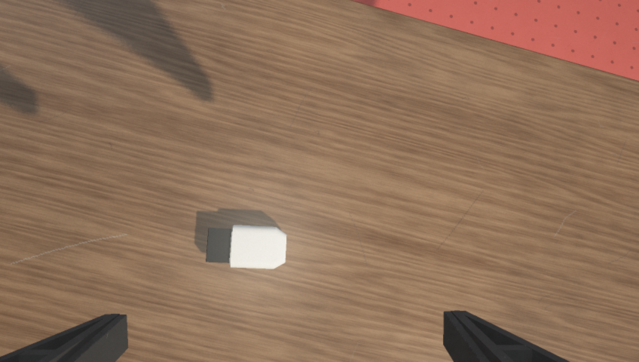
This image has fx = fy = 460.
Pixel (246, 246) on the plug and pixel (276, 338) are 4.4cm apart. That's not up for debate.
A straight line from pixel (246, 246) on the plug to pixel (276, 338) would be 4.4cm long.
